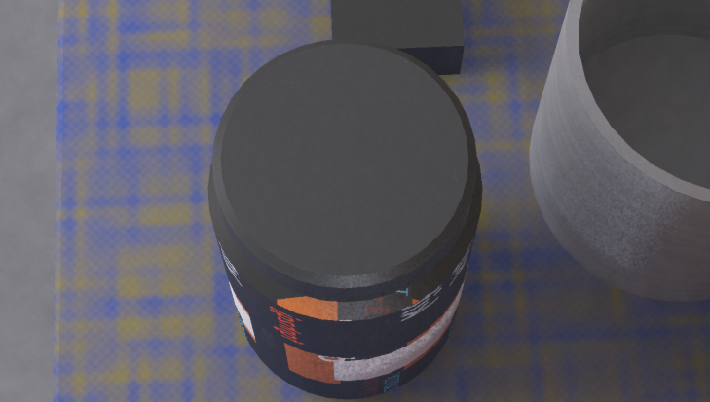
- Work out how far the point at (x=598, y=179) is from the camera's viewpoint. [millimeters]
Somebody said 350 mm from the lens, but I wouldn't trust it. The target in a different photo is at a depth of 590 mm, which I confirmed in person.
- ~386 mm
